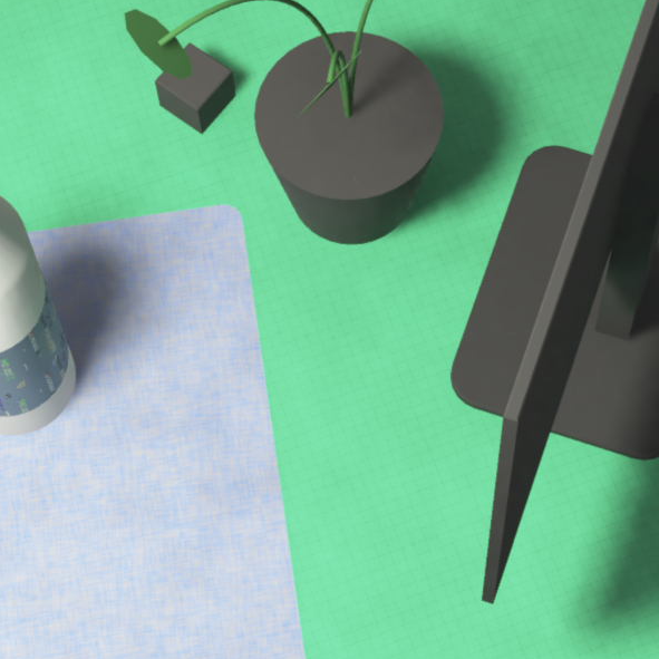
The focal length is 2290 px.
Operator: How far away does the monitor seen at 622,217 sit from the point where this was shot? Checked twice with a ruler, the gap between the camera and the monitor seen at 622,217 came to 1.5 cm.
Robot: 1.5 cm can't be right. It looks like about 1.48 m.
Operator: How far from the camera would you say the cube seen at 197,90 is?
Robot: Around 1.71 m.
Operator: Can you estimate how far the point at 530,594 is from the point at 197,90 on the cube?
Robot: Around 0.45 m.
